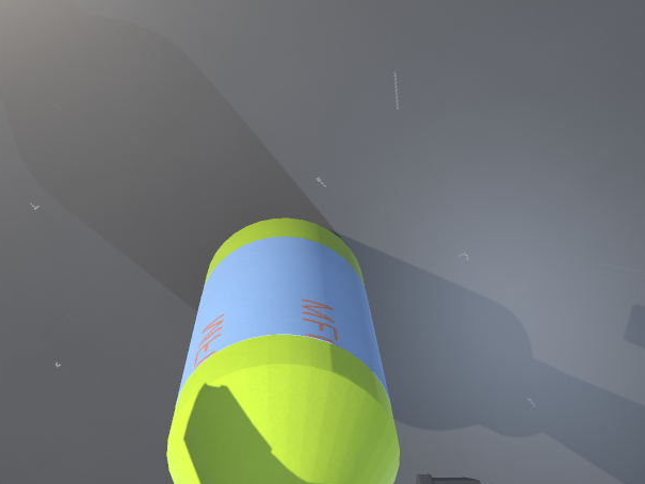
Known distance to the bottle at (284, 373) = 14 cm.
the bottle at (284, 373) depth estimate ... 14 cm
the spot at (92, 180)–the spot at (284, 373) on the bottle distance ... 10.3 cm
